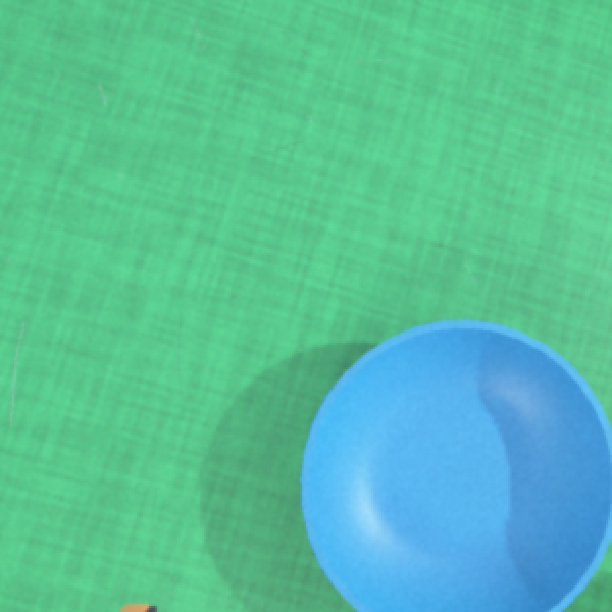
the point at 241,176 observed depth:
0.282 metres
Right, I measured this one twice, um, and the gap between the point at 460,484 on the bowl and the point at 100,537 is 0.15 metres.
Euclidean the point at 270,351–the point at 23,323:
0.101 metres
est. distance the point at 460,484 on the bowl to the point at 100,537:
0.15 metres
